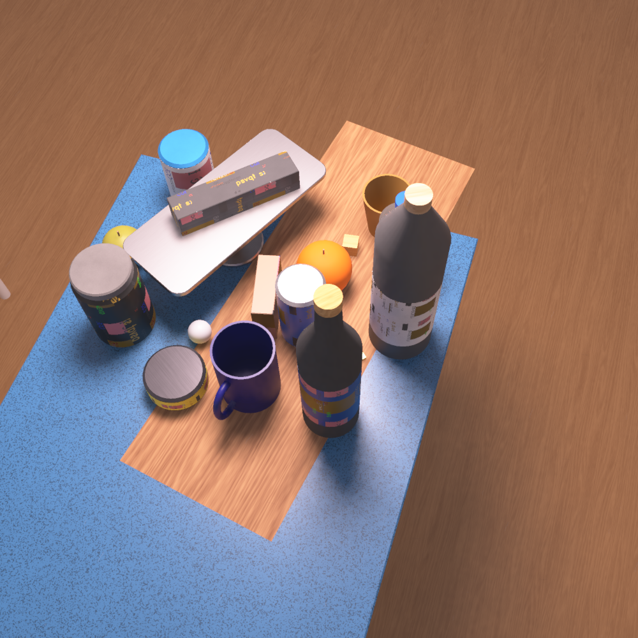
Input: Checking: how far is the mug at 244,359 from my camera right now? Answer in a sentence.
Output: The distance between the lens and the mug at 244,359 is 109.4 cm.
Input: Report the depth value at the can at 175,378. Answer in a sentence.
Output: The can at 175,378 is at a depth of 105.1 cm.
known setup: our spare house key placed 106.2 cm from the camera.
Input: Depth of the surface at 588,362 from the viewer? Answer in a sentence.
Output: The z-distance from the camera to the surface at 588,362 is 200.6 cm.
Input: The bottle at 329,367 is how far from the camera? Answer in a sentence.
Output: The z-distance from the camera to the bottle at 329,367 is 87 cm.
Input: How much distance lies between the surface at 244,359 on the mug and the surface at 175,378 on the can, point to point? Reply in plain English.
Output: Straight-line distance, the surface at 244,359 on the mug to the surface at 175,378 on the can: 9.9 cm.
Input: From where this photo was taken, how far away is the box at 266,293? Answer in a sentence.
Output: The scene depth at the box at 266,293 is 106.9 cm.
